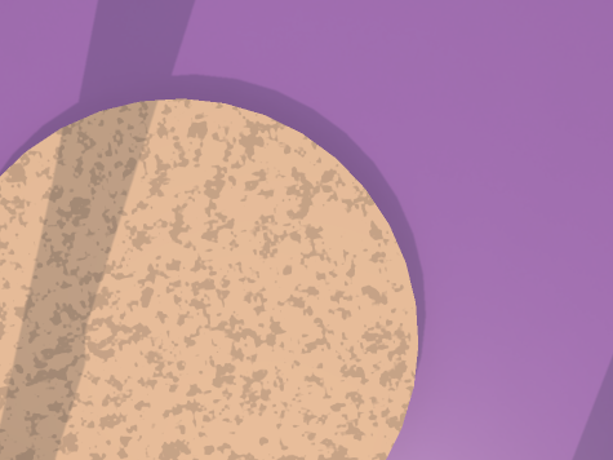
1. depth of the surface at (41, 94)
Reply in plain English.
The distance from the camera to the surface at (41, 94) is 16 cm.
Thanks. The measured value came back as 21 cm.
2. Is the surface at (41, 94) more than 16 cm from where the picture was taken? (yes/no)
yes
